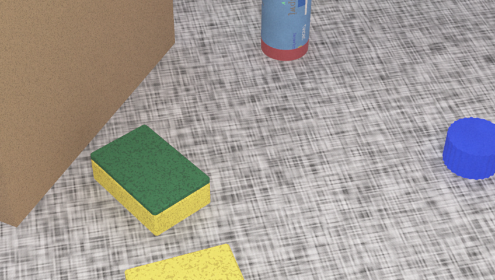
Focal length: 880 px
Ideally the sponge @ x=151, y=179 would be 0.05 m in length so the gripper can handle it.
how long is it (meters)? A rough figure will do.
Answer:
approx. 0.1 m
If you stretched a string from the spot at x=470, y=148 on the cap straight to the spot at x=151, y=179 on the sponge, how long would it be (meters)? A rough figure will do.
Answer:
approx. 0.29 m
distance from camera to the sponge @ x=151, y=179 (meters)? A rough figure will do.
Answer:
approx. 0.78 m
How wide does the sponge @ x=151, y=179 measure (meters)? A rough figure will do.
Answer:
approx. 0.07 m
